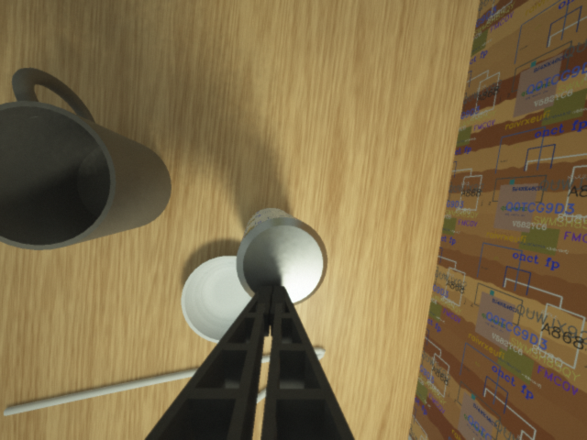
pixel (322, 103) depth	27.5 cm
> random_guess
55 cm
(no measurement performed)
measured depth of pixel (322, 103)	27.5 cm
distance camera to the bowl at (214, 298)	27.4 cm
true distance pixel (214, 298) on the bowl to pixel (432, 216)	25.9 cm
